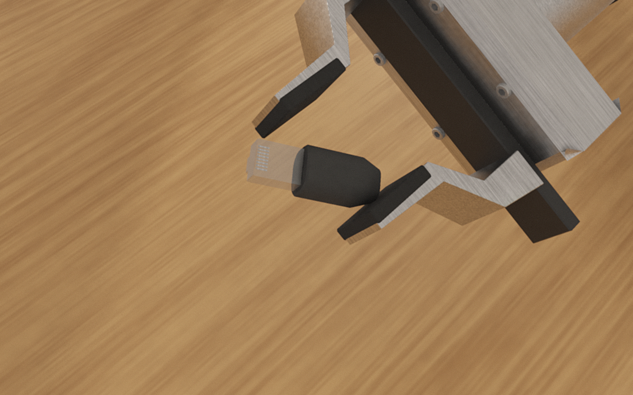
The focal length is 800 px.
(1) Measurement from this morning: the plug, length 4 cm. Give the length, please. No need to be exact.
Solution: 4 cm
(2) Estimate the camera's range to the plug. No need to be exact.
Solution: about 23 cm
